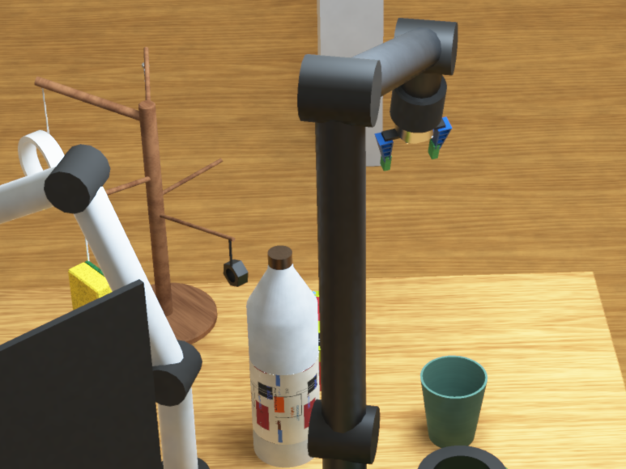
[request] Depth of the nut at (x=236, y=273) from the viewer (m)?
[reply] 2.19 m
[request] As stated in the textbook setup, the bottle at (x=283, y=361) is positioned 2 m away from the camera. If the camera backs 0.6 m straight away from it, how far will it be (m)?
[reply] 2.6 m
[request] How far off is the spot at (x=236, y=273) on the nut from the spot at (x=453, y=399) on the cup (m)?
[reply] 0.33 m
